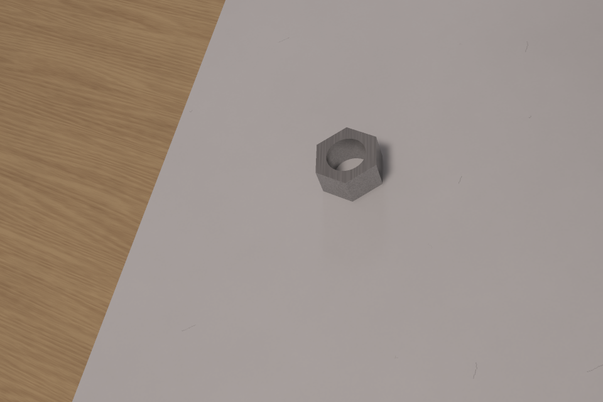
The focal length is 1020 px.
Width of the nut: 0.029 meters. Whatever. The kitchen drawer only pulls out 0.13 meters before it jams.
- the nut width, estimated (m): 0.029
